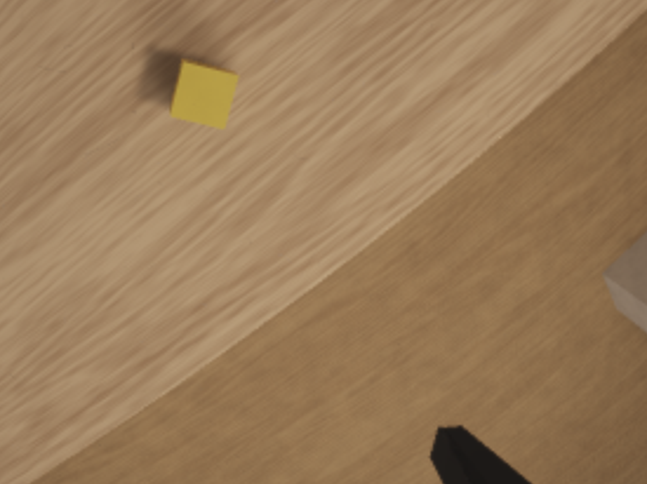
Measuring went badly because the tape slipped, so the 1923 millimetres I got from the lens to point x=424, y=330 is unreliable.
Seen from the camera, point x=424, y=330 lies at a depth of 1524 millimetres.
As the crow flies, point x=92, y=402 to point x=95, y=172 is 193 millimetres.
